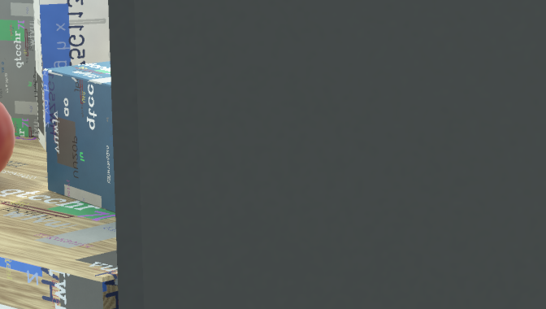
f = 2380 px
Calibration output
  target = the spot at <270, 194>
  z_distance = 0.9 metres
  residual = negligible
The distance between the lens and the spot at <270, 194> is 0.9 metres.
